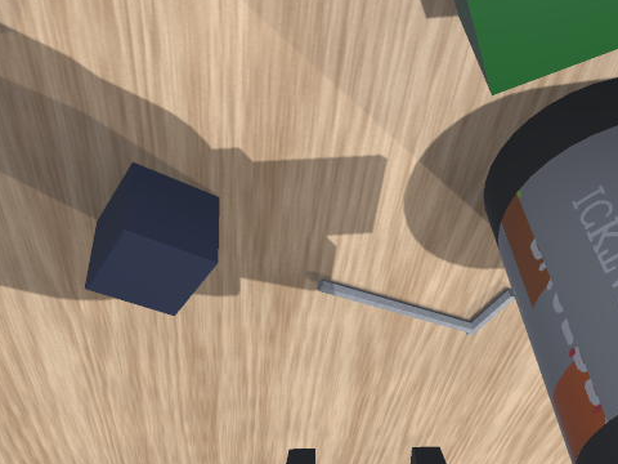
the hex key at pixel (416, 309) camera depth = 204 mm
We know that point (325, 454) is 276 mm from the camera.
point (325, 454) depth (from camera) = 276 mm
